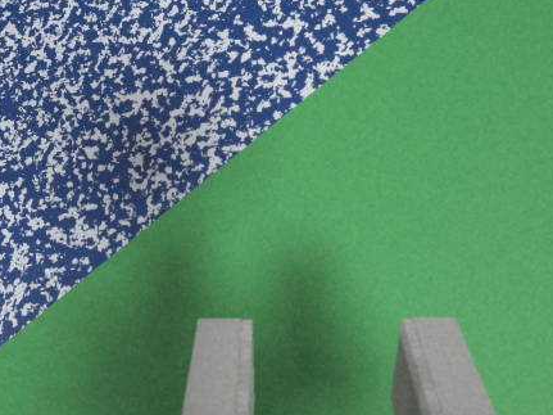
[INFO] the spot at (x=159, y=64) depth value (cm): 23
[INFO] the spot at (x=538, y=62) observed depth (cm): 19
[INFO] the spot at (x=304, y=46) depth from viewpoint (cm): 21
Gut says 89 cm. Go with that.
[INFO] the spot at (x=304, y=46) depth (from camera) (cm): 21
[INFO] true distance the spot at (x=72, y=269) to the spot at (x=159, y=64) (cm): 9
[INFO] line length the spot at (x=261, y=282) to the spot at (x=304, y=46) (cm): 9
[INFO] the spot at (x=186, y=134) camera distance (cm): 22
